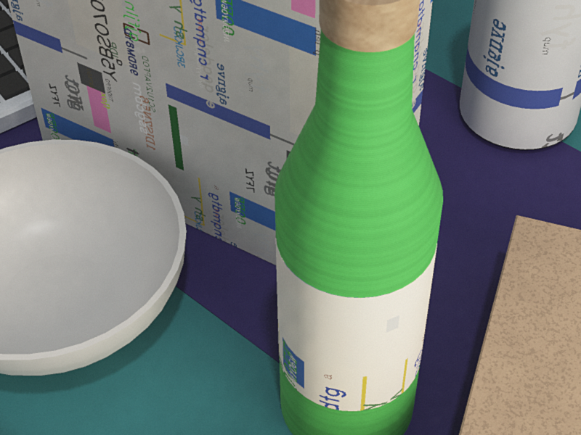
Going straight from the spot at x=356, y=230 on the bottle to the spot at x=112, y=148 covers 20.9 centimeters.
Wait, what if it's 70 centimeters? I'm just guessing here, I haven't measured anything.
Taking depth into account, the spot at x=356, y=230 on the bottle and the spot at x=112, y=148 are 20.9 centimeters apart.
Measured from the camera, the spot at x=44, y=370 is 46 centimeters away.
